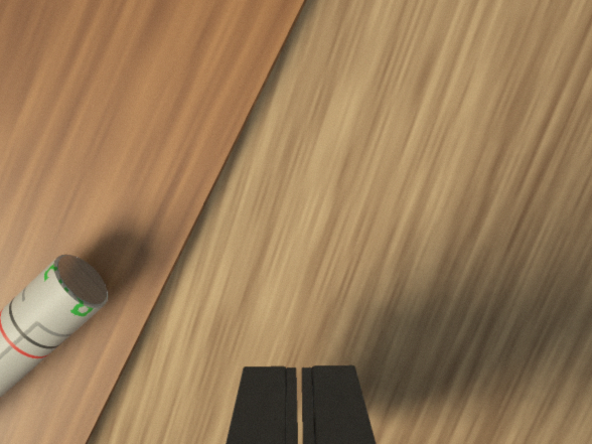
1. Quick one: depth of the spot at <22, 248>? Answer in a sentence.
It's roughly 113 millimetres from the lens.
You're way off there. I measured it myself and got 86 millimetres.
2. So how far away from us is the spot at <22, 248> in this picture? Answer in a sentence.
The stated value is 86 millimetres.
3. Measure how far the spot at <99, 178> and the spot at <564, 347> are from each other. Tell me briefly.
58 millimetres
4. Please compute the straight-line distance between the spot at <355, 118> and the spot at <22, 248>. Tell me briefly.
45 millimetres
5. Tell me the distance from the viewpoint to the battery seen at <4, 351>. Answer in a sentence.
The depth is 80 millimetres.
